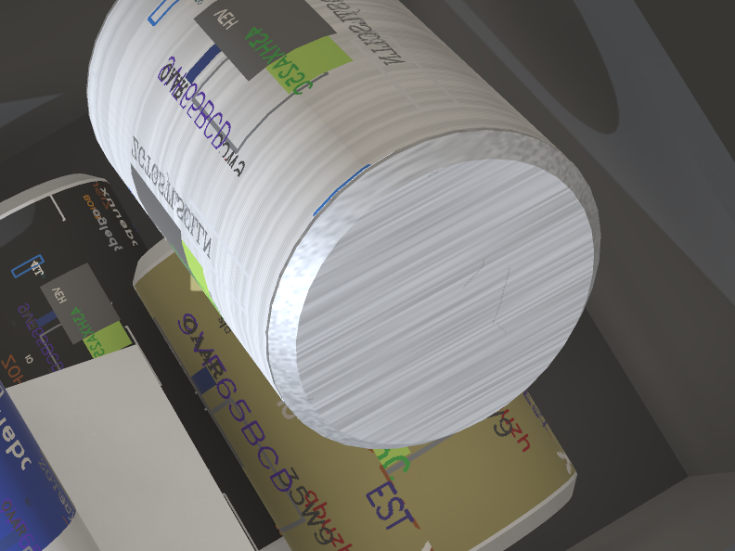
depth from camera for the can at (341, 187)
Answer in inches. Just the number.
15

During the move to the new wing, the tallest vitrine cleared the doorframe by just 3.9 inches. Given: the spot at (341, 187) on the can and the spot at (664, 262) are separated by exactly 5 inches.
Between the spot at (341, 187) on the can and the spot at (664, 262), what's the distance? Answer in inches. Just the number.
5

